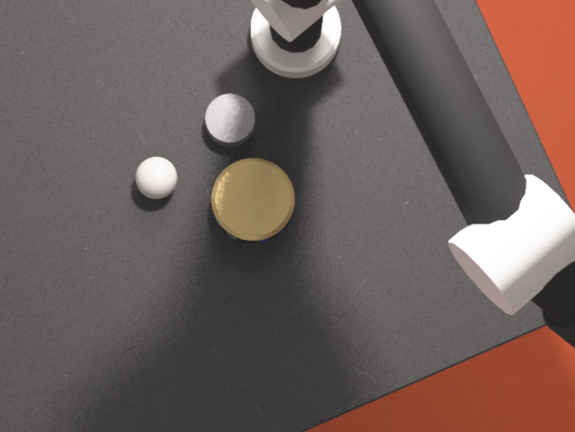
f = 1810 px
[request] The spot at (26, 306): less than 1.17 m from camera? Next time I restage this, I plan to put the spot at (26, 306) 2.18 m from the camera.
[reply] no
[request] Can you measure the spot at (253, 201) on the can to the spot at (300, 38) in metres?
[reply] Just about 0.17 m.
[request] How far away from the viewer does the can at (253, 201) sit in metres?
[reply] The camera is 1.84 m from the can at (253, 201).
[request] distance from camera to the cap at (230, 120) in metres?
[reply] Maybe 1.86 m.
